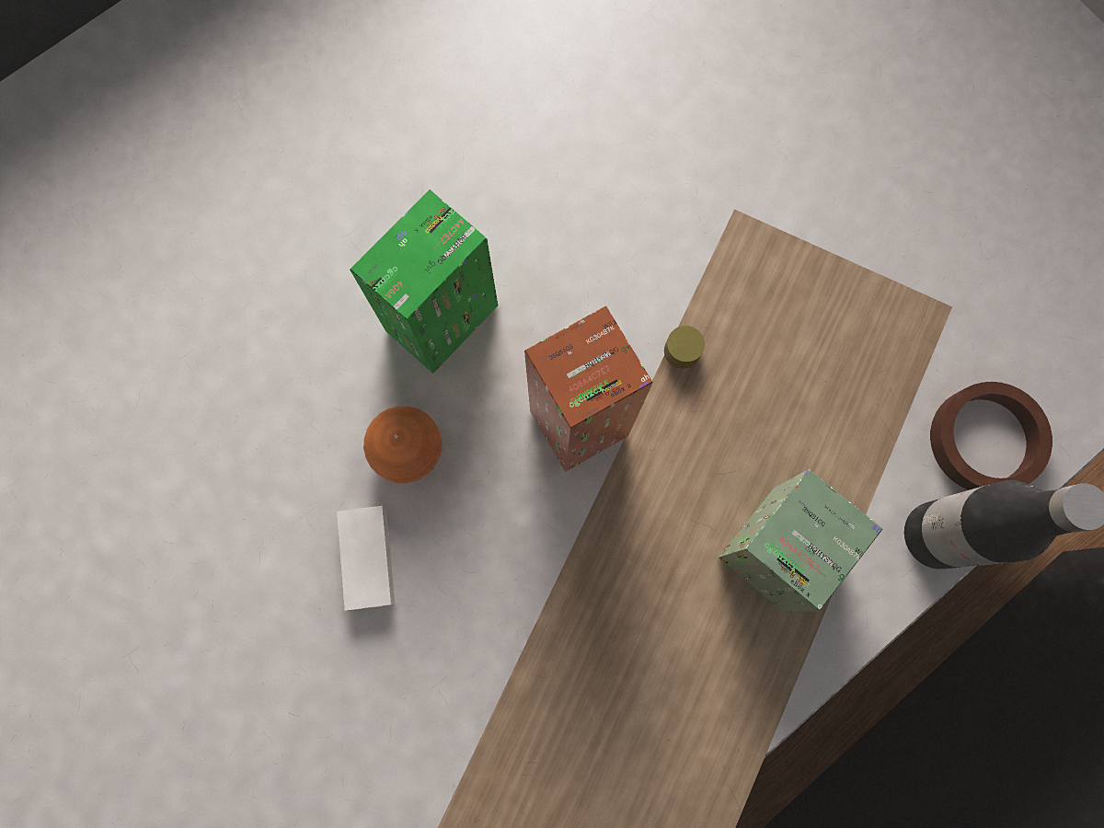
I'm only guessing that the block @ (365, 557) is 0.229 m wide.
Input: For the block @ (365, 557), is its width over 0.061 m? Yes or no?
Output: No
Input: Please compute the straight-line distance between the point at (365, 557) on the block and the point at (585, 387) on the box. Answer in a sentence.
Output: Taking depth into account, the point at (365, 557) on the block and the point at (585, 387) on the box are 0.279 m apart.
